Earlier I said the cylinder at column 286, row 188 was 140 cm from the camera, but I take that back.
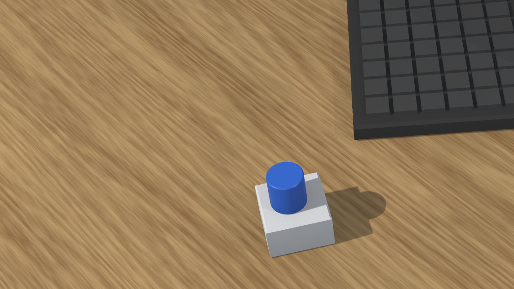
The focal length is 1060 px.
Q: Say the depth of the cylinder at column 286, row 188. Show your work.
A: True size ≈ 3.2 cm
Edge pixels: (282, 162), (291, 213)
Size in the image = sqrt((291 - 282)^2 + (213 - 162)^2) = 52 px
Depth = focal length * true size / size in the image = 1060 * 3.2 / 52 = 65.2 cm
